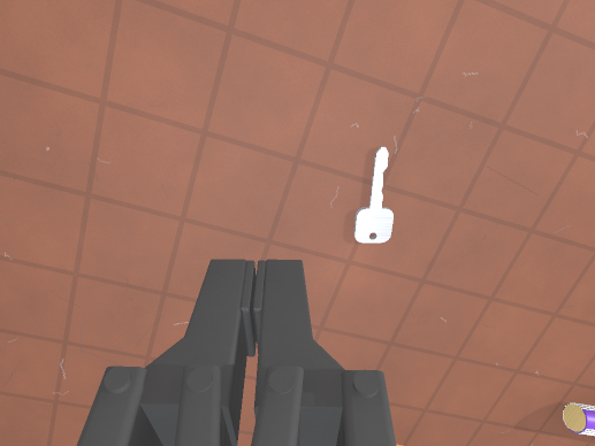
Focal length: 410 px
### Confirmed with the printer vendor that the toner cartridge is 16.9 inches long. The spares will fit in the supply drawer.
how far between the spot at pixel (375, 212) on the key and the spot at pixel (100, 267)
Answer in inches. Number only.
5.6

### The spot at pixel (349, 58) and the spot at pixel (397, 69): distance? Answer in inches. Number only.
0.9

